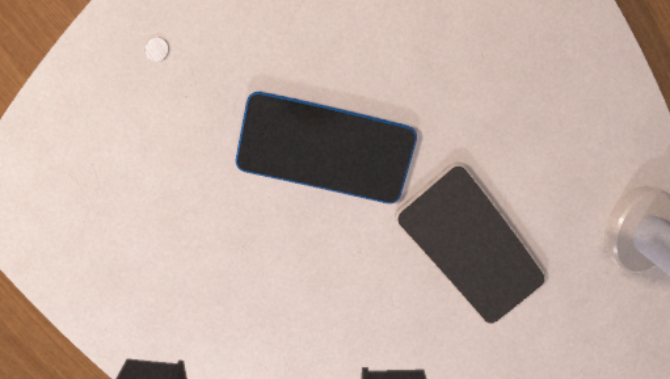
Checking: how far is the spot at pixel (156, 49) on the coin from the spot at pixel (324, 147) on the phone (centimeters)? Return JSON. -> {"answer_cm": 16.2}
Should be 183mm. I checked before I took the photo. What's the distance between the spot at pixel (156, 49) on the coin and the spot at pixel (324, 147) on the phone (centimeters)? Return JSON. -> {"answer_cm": 18.3}
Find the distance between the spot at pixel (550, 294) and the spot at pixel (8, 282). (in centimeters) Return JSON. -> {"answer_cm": 172.1}
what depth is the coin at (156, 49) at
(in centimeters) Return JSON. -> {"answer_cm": 38.9}
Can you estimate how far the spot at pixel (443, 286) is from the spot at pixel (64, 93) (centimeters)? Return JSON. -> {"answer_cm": 44.4}
